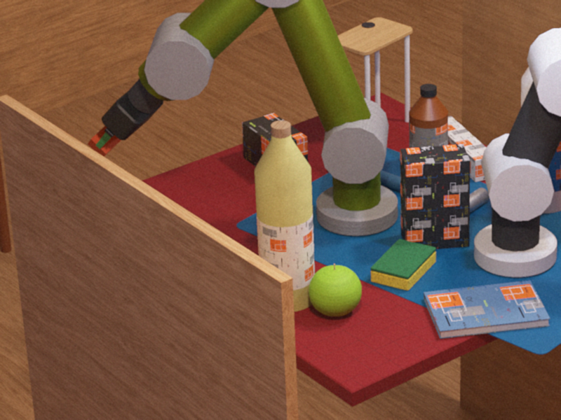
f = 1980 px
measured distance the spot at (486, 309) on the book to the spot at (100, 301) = 2 ft.
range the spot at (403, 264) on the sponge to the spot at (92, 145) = 2 ft.
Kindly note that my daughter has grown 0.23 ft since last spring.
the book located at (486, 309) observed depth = 10 ft.
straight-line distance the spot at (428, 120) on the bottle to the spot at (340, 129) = 1 ft.
